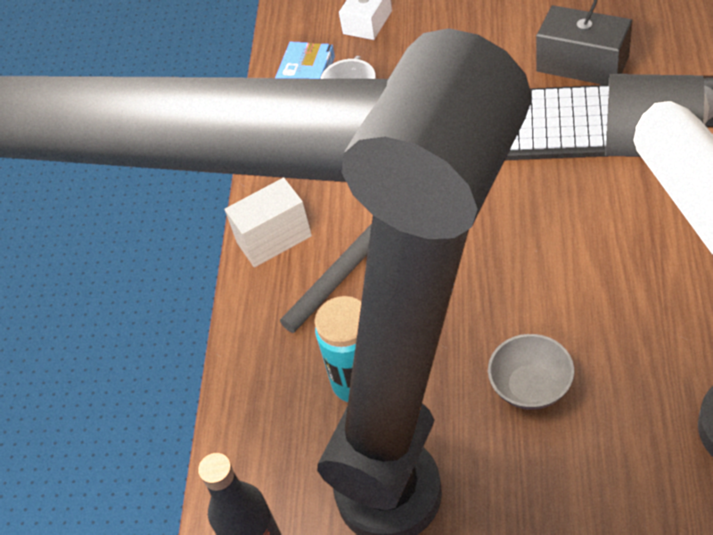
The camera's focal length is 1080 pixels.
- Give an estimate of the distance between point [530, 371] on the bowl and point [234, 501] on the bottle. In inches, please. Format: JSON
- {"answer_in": 16.6}
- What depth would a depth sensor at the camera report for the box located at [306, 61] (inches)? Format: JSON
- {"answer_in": 64.8}
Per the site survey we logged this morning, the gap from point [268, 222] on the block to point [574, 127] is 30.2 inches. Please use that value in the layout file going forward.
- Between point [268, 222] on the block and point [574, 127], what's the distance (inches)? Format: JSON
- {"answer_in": 30.2}
